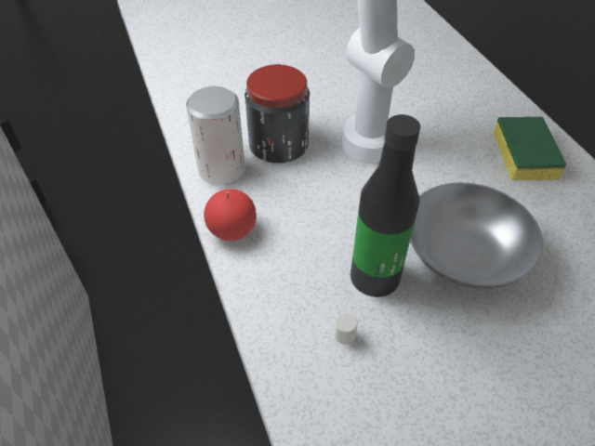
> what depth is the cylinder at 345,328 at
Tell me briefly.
Maybe 58.6 centimetres.
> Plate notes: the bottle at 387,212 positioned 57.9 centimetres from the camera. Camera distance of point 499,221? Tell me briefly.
Depth: 75.2 centimetres.
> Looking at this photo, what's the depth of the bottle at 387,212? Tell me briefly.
From what you told me, 57.9 centimetres.
